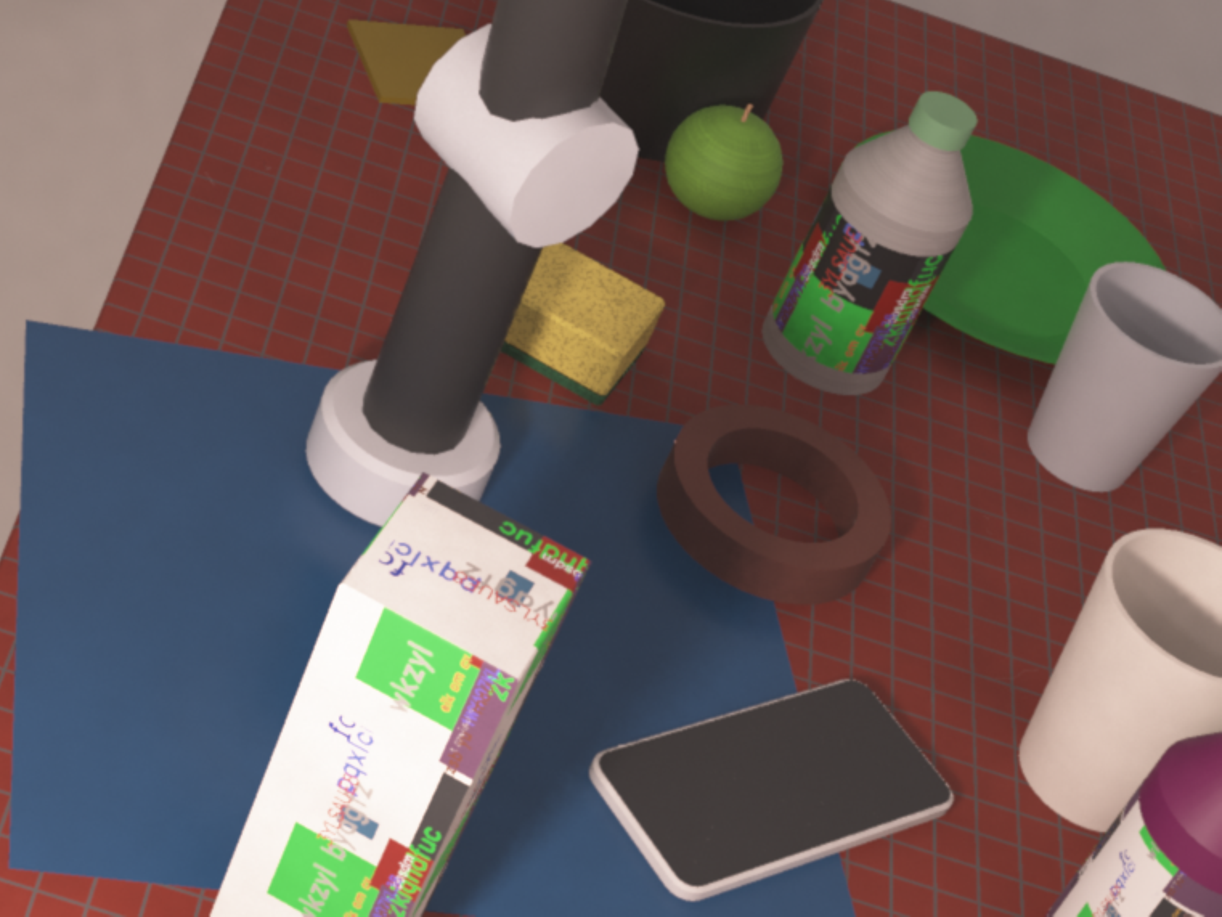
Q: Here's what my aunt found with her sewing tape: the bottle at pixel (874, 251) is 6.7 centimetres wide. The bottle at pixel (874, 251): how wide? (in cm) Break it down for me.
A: True size = 6.7 cm (as stated)
No estimate is needed, so the answer is 6.7 cm.
